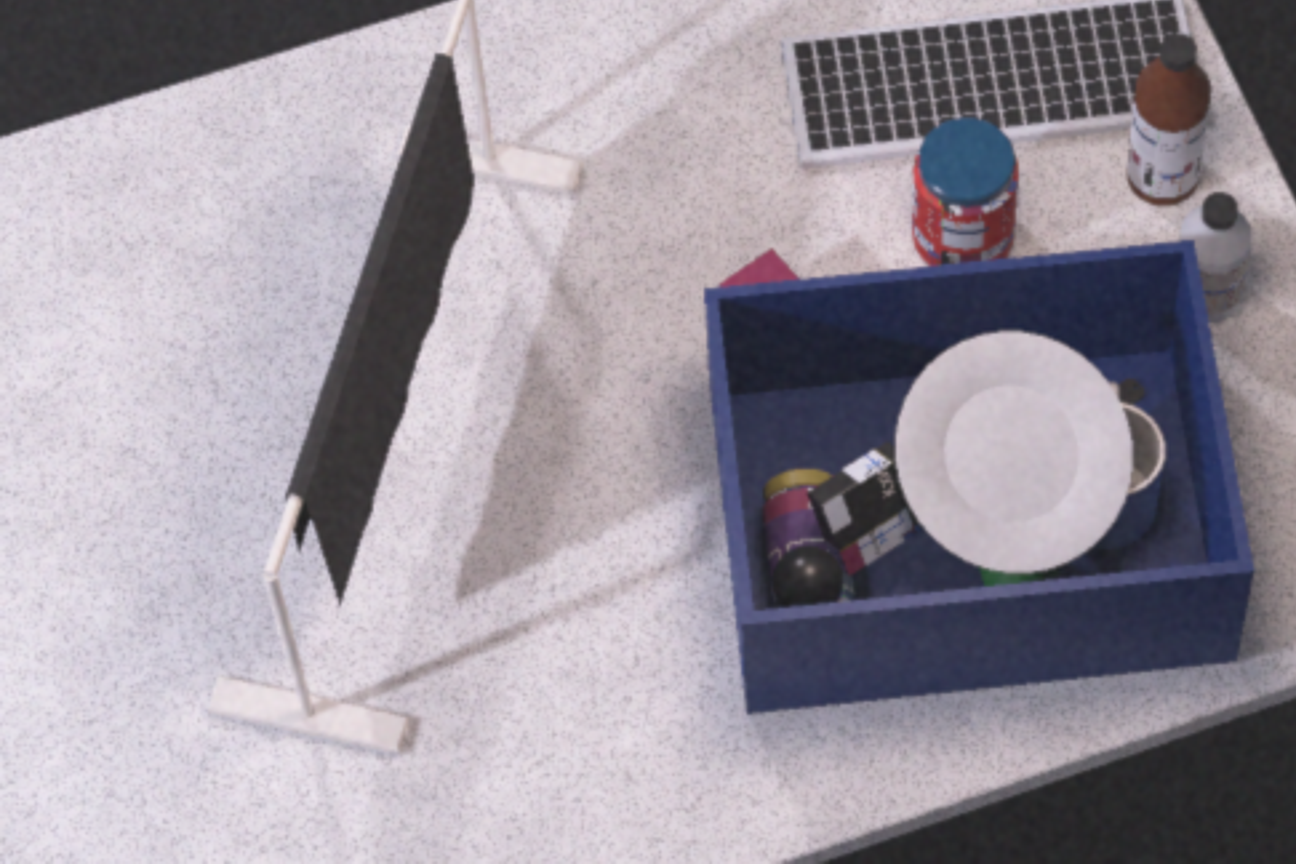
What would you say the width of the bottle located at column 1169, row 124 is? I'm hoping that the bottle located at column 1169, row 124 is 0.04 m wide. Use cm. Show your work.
Depth ≈ 349.0 cm
Opposite edges: (1134, 114), (1206, 125)
Apparent span = √((1206 - 1134)² + (125 - 114)²) = 73 px
Focal length ≈ 4160 px
True span = depth × apparent span / focal length = 349.0 × 73 / 4160 = 6.1 cm
